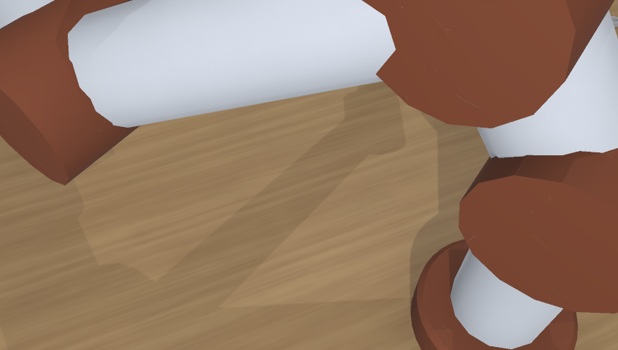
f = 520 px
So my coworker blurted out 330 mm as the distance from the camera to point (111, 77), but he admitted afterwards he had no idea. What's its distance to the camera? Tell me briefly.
The camera is 251 mm from point (111, 77).
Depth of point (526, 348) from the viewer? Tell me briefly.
It's about 340 mm away.
